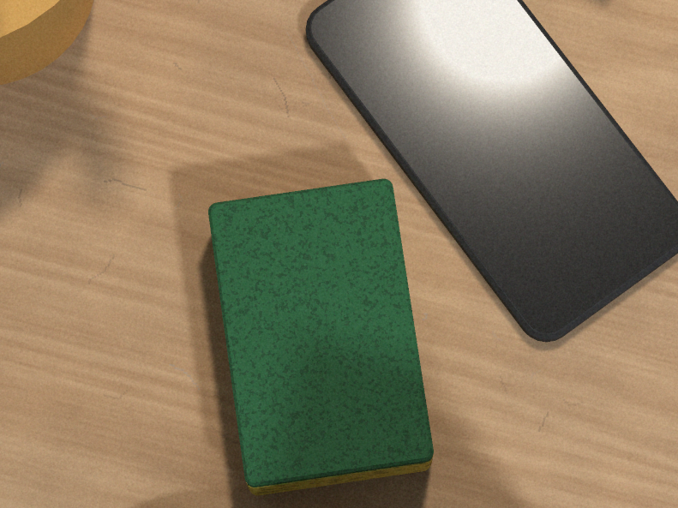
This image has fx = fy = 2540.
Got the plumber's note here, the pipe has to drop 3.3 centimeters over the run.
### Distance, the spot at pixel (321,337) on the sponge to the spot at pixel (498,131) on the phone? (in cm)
It comes to 10.2 centimeters.

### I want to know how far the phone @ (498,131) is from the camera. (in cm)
Approximately 89.5 centimeters.

